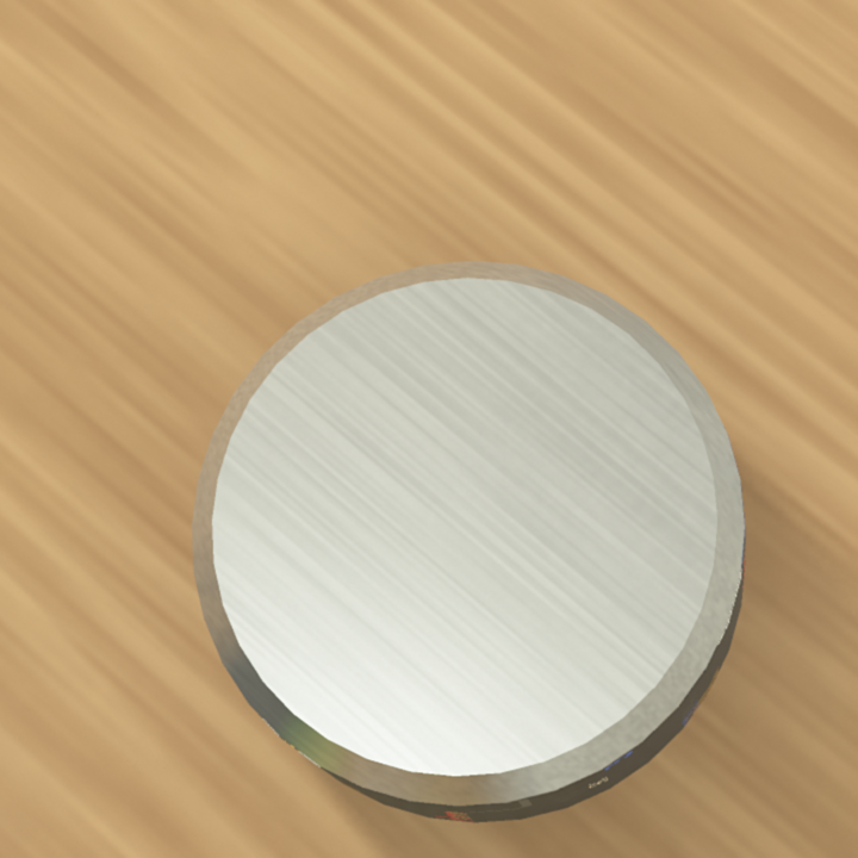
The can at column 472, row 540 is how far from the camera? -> 40.2 cm
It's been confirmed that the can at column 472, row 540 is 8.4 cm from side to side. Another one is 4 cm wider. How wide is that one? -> 12.4 cm
